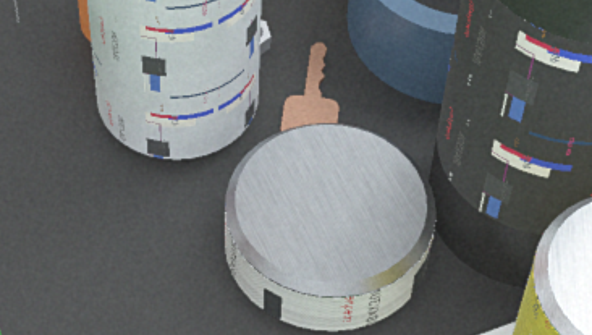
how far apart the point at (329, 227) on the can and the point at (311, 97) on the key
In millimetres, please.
Roughly 96 mm

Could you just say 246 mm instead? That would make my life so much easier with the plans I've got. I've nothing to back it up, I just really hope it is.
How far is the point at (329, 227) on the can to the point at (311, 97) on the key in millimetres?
Roughly 96 mm

